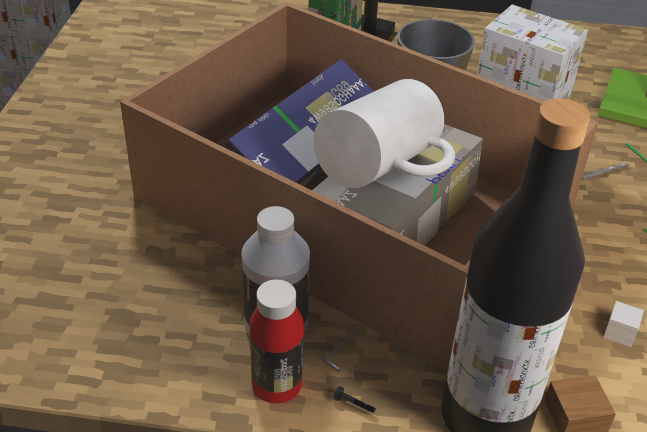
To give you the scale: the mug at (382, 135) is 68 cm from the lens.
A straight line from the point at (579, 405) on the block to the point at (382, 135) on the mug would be 24.9 cm long.
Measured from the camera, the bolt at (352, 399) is 65.1 cm away.
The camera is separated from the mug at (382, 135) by 68 cm.
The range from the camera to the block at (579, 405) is 63.4 cm.
